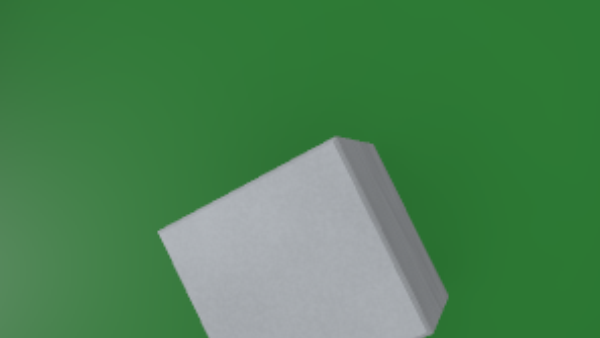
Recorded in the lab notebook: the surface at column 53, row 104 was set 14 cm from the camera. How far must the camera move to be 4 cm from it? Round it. 10 cm.
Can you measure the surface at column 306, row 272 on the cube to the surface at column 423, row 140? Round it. Approximately 4 cm.
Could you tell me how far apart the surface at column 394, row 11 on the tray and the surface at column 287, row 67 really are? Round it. Approximately 2 cm.
